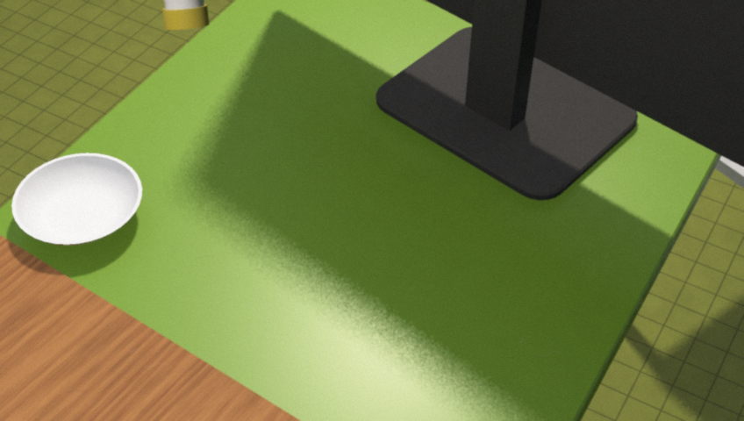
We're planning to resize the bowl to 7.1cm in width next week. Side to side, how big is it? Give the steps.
Distance from the camera: about 100.2 cm
Edges: (13, 199), (139, 199)
Size in pixels = 139 - 13 = 126 px
Focal length: about 1130 px
Physical size = distance from the camera * size in pixels / focal length = 100.2 * 126 / 1130 = 11.2 cm
